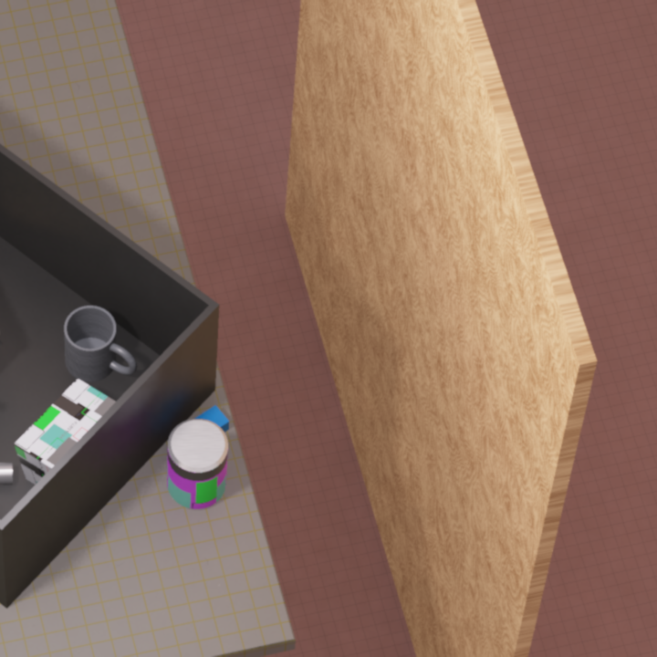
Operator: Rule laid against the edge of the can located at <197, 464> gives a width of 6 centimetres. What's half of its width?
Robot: 3 centimetres.
